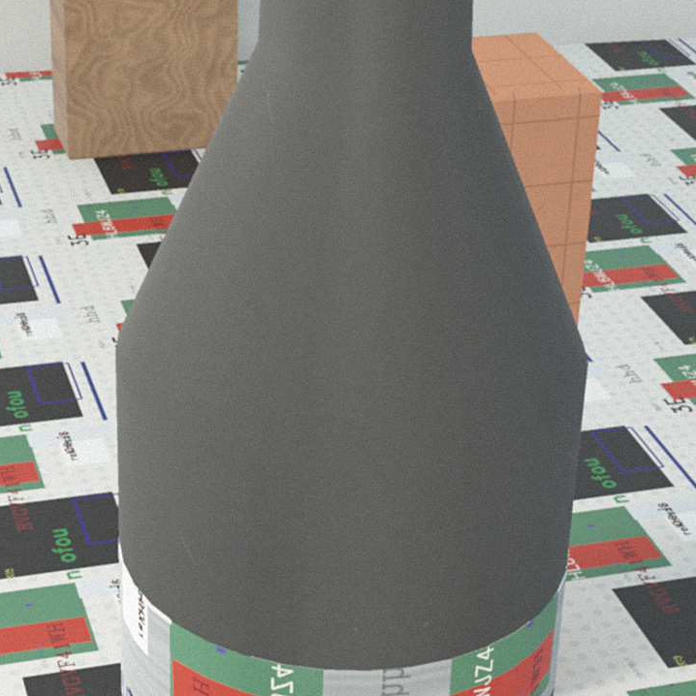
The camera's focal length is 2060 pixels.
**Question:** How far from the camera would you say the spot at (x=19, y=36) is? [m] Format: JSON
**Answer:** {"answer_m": 3.17}

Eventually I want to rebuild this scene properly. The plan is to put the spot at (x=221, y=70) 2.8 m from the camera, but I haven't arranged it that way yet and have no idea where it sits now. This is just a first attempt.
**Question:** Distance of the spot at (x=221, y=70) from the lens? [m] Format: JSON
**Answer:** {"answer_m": 2.91}

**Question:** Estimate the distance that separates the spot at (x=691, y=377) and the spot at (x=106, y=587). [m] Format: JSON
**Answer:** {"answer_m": 0.78}

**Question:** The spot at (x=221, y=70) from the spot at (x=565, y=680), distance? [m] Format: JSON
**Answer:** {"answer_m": 1.29}

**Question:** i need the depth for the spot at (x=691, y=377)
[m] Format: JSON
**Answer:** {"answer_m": 2.41}

